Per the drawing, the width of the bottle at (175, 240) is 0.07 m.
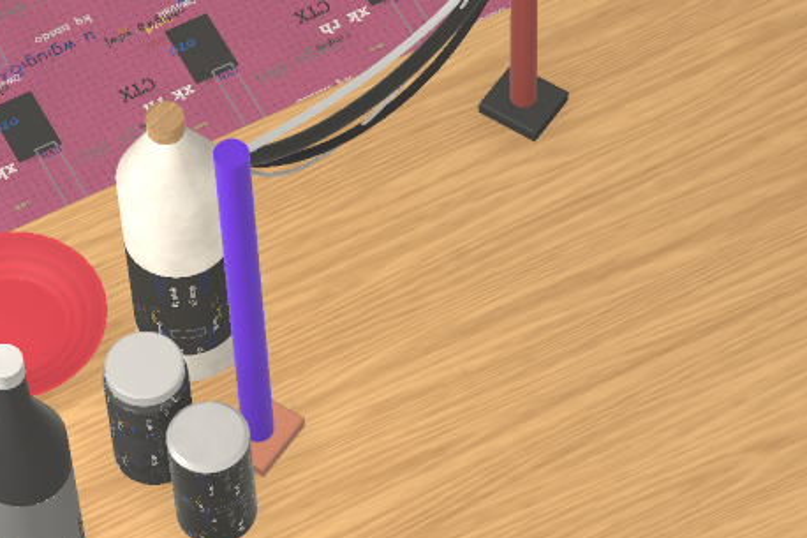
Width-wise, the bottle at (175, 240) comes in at 0.07 m.
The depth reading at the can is 3.05 m.
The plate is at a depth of 3.25 m.
